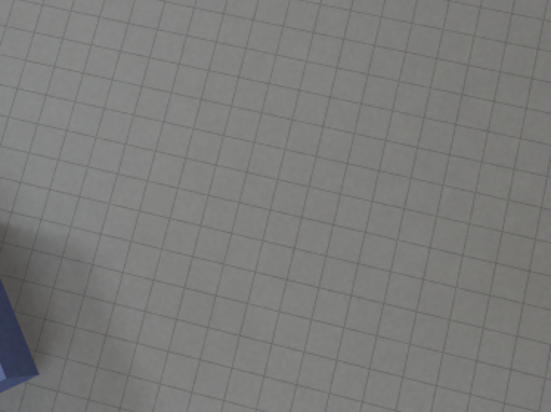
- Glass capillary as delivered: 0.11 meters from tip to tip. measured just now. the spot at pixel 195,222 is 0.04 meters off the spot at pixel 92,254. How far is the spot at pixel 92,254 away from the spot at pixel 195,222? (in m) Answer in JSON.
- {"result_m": 0.04}
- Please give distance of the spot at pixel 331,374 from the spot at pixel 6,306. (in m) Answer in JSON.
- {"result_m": 0.118}
